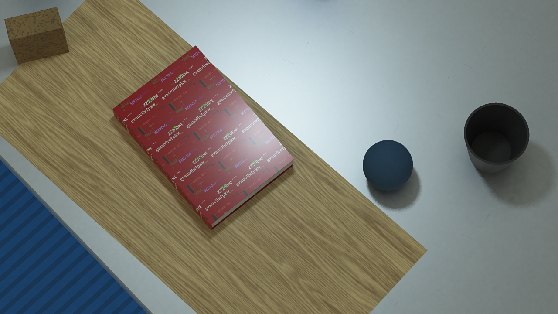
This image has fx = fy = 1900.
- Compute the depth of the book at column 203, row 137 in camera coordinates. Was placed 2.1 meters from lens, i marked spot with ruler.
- 2.1 meters
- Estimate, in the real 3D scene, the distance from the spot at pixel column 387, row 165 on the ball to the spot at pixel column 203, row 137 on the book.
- 0.21 meters
